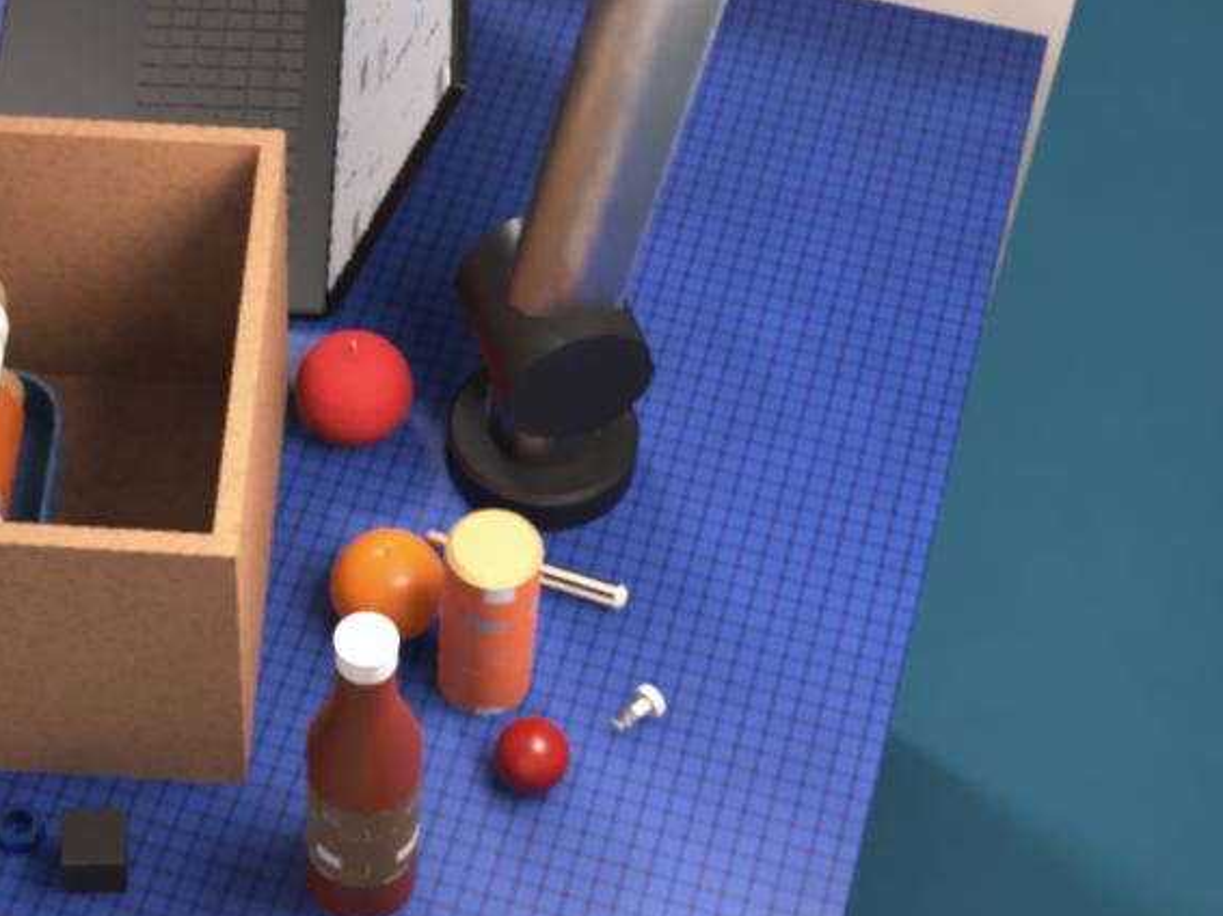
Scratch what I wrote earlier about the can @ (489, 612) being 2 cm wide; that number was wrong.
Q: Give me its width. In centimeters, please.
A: Looks like 5 cm.
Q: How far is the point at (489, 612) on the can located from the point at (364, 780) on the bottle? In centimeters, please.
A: Close to 15 cm.
